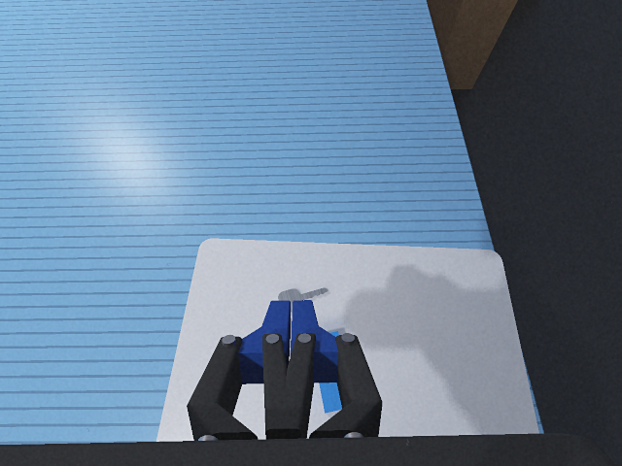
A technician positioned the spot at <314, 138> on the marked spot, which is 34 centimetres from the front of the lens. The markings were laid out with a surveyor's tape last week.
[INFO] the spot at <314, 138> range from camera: 34 centimetres
